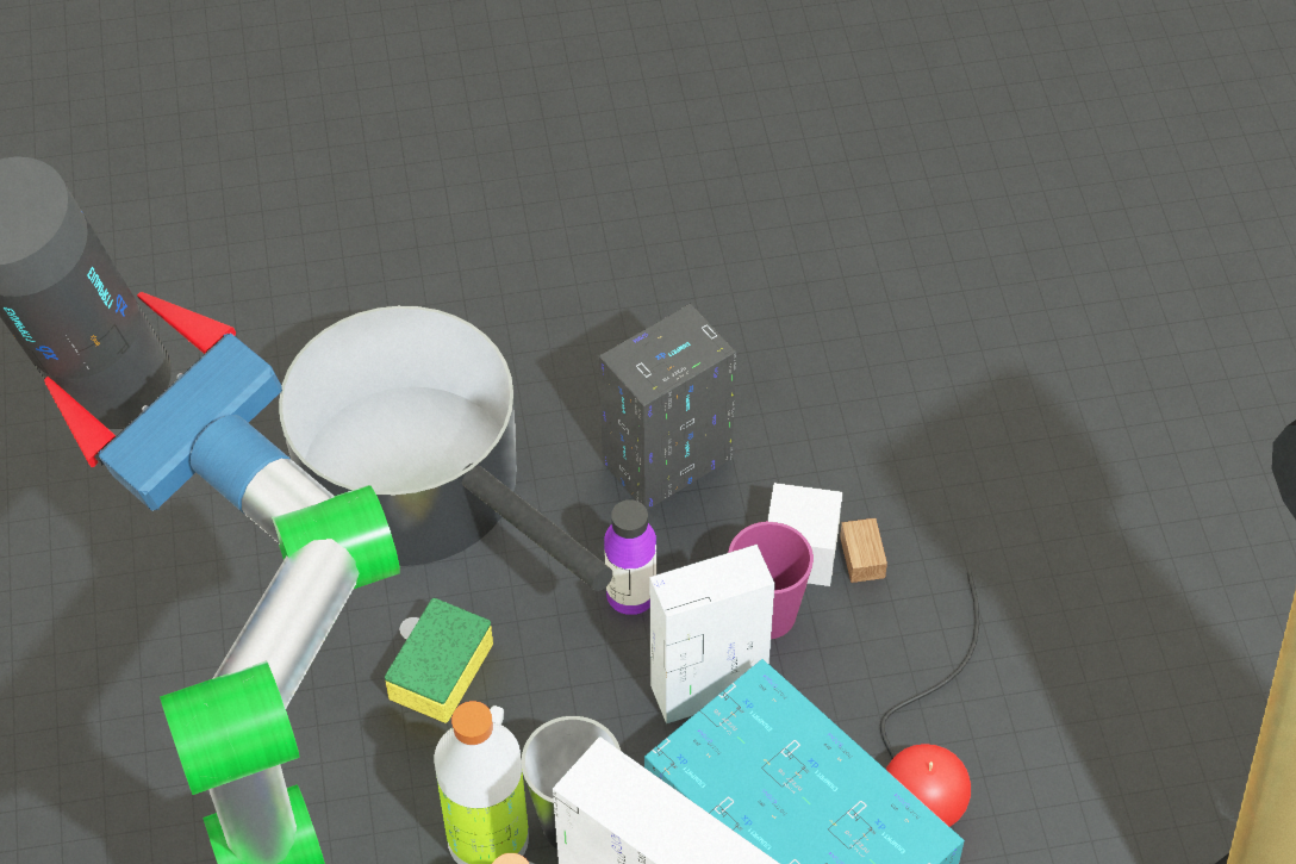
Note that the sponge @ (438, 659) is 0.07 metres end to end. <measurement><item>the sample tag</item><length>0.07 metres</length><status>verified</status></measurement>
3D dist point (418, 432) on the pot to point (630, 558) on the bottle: 0.21 metres
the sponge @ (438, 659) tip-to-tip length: 0.07 metres
